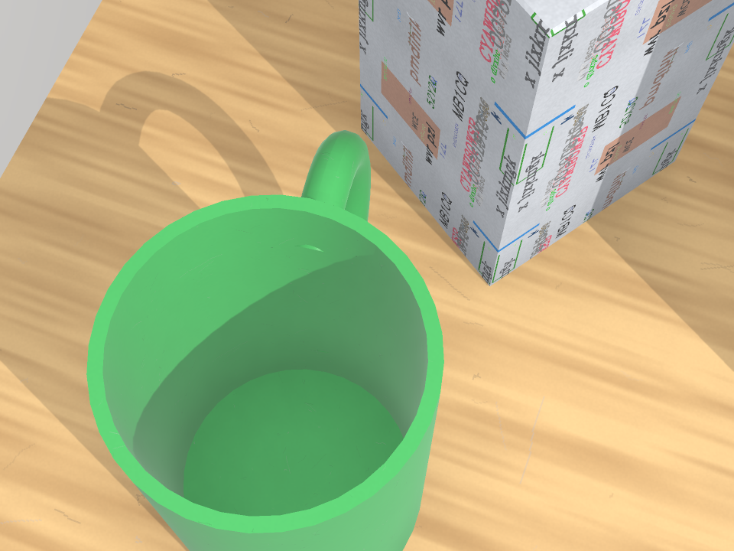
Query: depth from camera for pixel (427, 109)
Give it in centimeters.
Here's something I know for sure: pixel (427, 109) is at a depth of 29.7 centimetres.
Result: 29.7
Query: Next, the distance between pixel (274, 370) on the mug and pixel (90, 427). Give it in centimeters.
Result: 5.3
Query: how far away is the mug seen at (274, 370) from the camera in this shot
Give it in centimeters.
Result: 31.8
